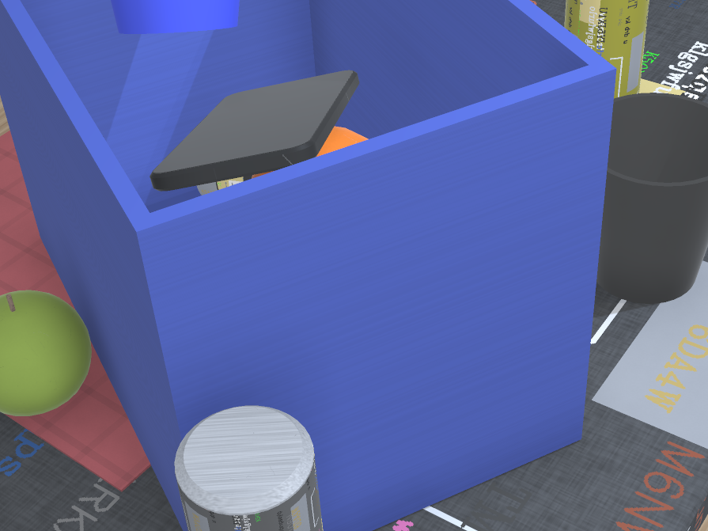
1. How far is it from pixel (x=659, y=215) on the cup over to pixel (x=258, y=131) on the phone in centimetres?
22.5 centimeters.
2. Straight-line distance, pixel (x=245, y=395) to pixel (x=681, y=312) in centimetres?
30.3 centimeters.
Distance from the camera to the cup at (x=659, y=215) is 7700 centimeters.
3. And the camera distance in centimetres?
Roughly 66.3 centimeters. The 7700 centimeters figure must have the wrong number or unit.
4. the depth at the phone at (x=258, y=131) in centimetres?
57.1 centimeters.
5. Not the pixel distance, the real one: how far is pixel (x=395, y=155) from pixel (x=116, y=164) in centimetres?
10.4 centimeters.
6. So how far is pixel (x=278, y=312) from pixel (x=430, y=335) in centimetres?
8.1 centimeters.
